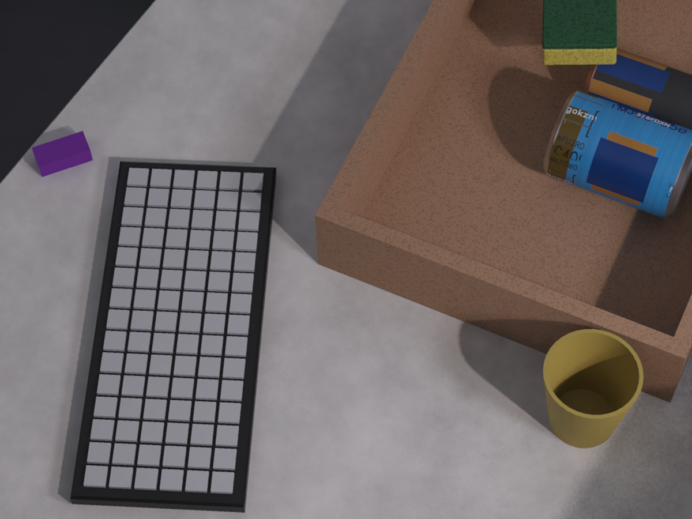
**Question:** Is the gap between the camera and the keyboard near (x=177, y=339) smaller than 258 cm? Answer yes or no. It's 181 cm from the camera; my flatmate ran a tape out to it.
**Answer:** yes

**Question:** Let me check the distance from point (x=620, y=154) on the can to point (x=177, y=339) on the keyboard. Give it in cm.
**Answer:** around 51 cm

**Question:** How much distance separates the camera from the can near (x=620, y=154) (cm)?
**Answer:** around 183 cm

